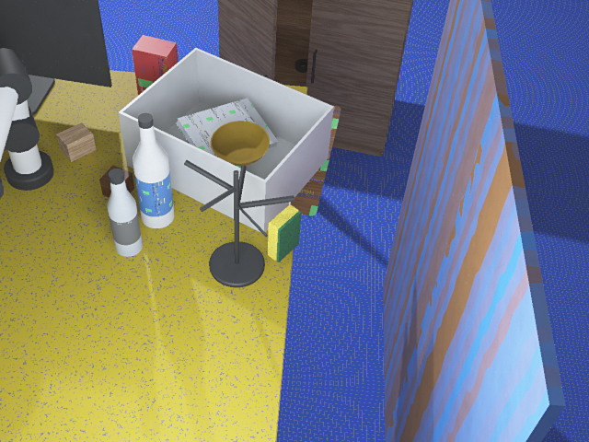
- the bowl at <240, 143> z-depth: 179 cm
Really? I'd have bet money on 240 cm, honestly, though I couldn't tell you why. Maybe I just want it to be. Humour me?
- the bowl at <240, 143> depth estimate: 179 cm
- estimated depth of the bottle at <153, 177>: 161 cm
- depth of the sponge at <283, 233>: 154 cm
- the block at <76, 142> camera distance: 183 cm
